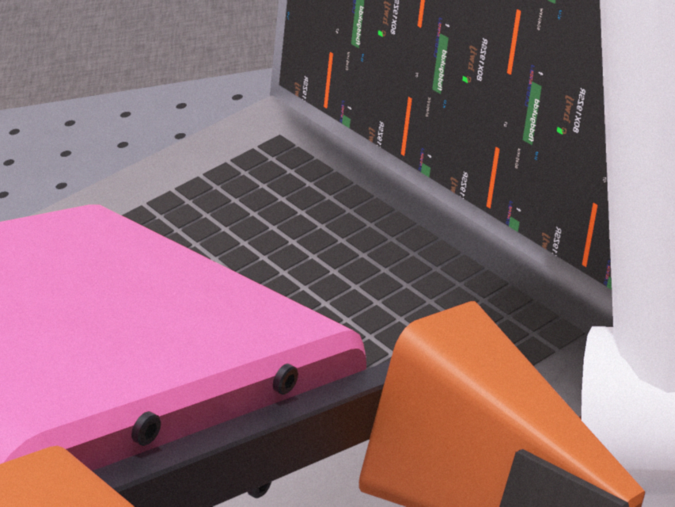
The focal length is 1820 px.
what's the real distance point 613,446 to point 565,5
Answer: 12.7 in.
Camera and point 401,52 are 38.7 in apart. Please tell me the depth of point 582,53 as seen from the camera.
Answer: 34.2 in.
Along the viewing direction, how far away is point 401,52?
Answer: 38.7 in.
